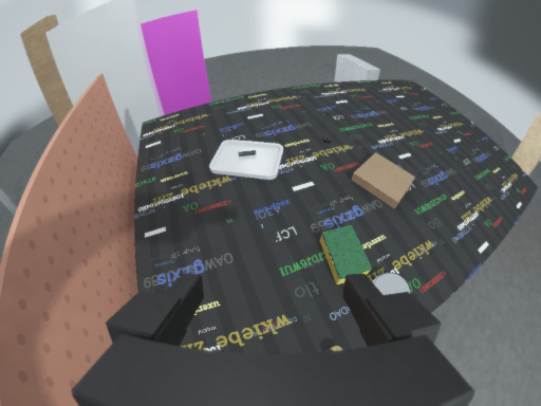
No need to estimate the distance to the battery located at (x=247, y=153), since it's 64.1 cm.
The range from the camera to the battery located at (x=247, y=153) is 64.1 cm.
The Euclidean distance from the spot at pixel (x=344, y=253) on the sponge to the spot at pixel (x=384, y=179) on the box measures 25.4 cm.
